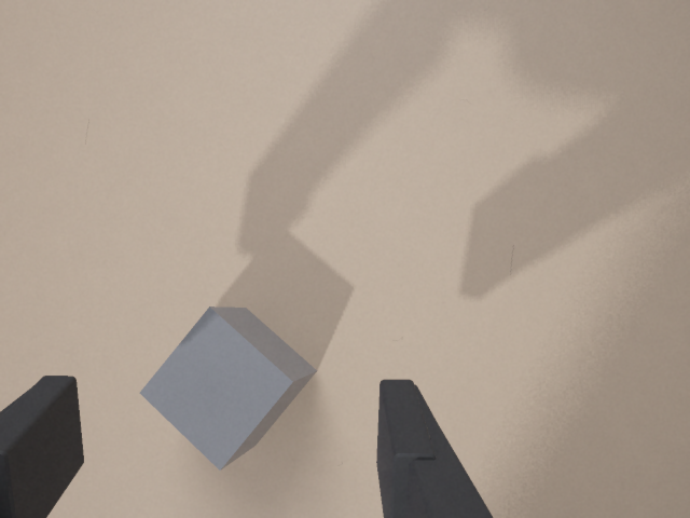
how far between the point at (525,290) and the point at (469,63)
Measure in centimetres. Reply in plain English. They're about 8.1 centimetres apart.
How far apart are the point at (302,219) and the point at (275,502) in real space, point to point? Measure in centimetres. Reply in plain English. Around 9.8 centimetres.
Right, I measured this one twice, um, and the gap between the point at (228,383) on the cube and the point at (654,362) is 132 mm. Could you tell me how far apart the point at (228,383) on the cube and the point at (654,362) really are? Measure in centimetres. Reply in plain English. I get 13.2 centimetres.
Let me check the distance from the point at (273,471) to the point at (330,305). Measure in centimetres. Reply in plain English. Straight line: 5.9 centimetres.
